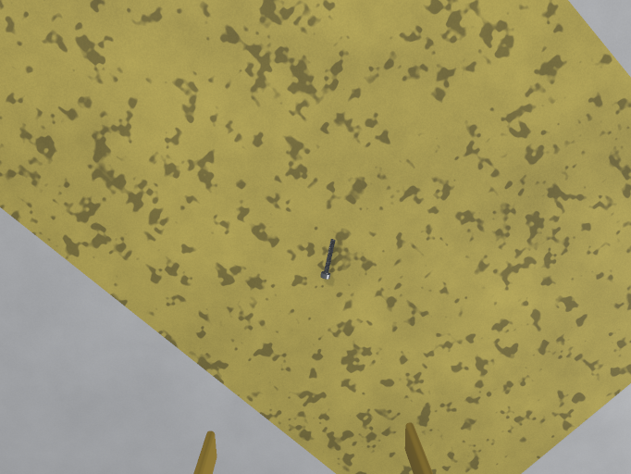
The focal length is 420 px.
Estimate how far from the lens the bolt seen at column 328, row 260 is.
around 24.7 cm
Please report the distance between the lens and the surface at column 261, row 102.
around 23.1 cm
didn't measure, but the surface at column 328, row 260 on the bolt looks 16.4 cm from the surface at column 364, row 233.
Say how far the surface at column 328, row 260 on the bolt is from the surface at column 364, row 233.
around 2.6 cm
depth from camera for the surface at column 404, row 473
around 28.7 cm
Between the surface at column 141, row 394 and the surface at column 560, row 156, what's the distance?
around 29.2 cm
